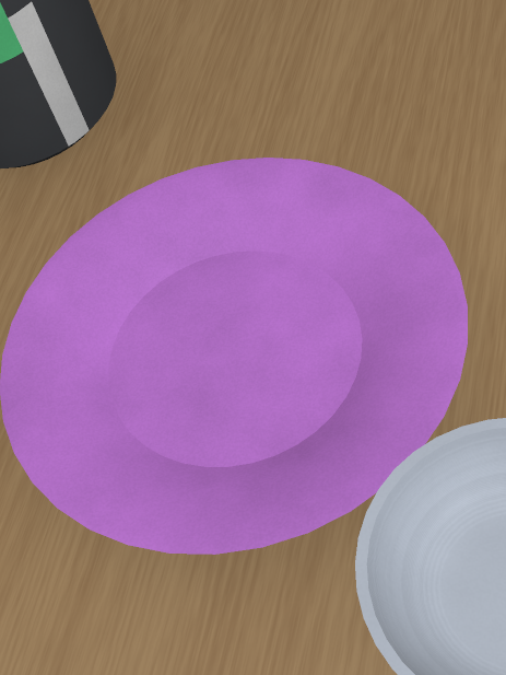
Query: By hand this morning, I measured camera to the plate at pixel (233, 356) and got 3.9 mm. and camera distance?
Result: It looks closer to 335 mm, so I'd double-check that 3.9 mm.
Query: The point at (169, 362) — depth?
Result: 338 mm
